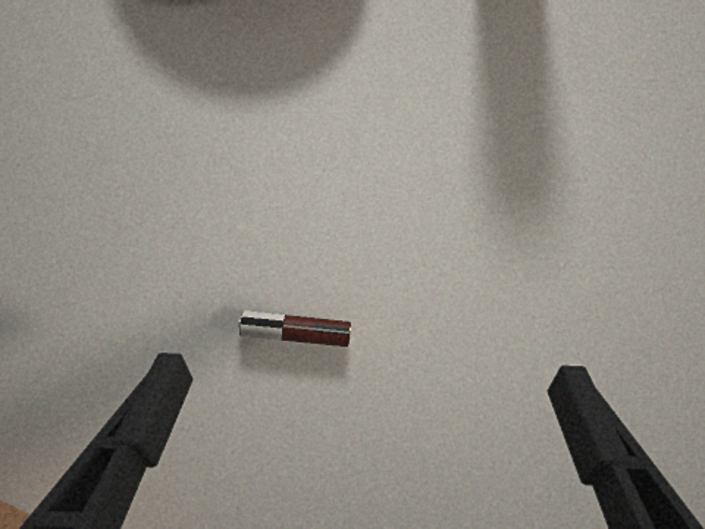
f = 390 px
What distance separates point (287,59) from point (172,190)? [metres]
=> 0.073 metres
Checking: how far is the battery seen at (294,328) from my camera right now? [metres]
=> 0.155 metres
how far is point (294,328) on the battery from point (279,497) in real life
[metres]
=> 0.074 metres
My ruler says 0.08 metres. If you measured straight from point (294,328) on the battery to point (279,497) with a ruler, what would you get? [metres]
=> 0.08 metres
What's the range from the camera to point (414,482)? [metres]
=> 0.182 metres
